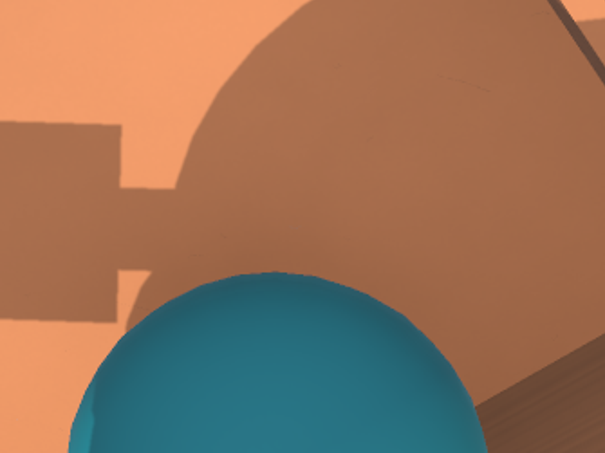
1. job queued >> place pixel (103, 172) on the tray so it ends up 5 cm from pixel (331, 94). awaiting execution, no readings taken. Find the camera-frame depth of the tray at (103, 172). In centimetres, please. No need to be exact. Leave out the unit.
16
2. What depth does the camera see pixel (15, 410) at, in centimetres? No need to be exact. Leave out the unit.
18
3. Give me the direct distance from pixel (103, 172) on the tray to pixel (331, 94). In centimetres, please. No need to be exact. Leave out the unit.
3
